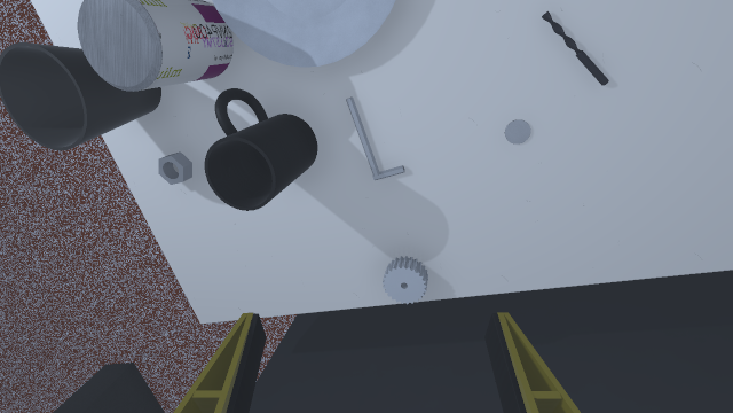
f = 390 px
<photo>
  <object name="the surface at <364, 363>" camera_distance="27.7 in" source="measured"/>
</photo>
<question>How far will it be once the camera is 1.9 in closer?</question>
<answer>25.8 in</answer>
